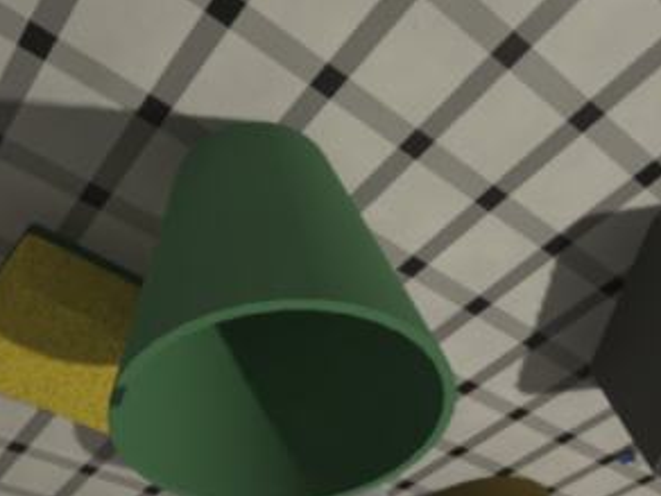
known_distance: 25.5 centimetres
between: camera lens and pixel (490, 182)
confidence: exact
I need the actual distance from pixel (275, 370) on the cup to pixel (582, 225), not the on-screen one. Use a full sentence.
The segment joining pixel (275, 370) on the cup and pixel (582, 225) has a length of 14.8 centimetres.
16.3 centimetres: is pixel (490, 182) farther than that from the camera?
Yes.
